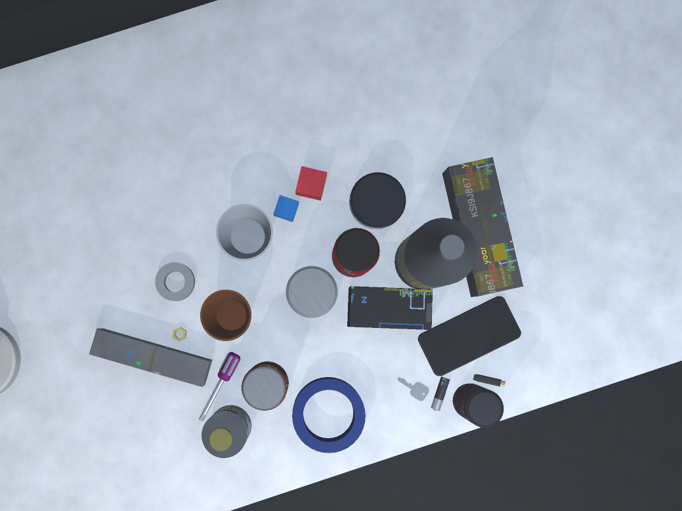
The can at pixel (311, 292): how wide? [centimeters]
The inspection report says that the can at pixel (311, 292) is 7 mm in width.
It looks closer to 7 centimeters, so I'd double-check that 7 mm.
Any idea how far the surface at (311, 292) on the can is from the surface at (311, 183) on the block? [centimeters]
18 centimeters
